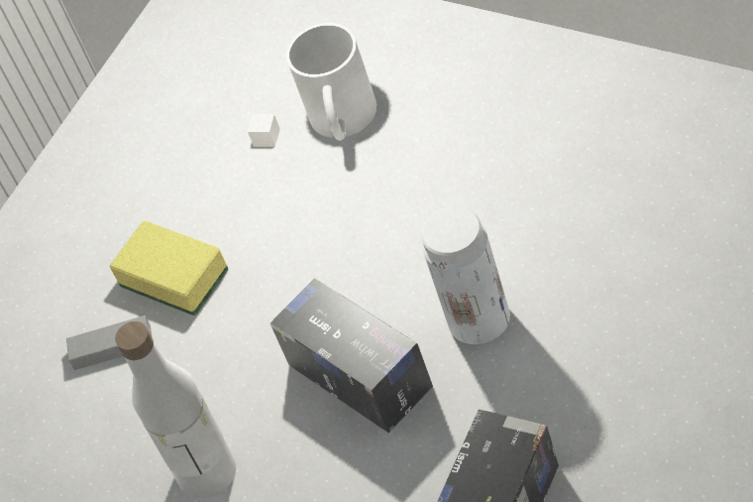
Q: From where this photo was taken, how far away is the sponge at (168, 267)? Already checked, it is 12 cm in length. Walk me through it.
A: Real span = 12.0 cm (as stated)
Opposite edges: (122, 248), (216, 285)
Span in pixels = sqrt((216 - 122)^2 + (285 - 248)^2) = 101 px
Focal length ≈ 2040 px
Depth = focal length * real span / span in pixels = 2040 * 12.0 / 101 = 242.4 cm
